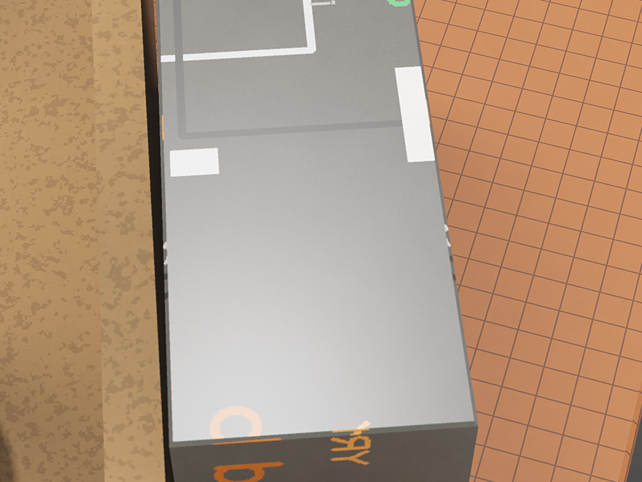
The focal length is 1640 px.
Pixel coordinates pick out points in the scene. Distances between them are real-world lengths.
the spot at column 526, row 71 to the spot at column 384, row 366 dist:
19 centimeters
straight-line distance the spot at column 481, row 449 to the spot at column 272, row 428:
11.6 centimeters
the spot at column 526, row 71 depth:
48.7 centimeters
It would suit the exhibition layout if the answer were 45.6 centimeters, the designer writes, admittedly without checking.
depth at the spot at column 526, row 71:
48.7 centimeters
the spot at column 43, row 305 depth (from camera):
43.3 centimeters
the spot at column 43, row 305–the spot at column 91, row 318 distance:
1.4 centimeters
